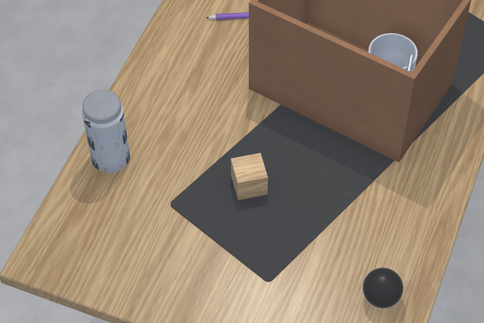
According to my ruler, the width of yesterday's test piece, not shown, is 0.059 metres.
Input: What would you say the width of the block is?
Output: 0.06 metres.
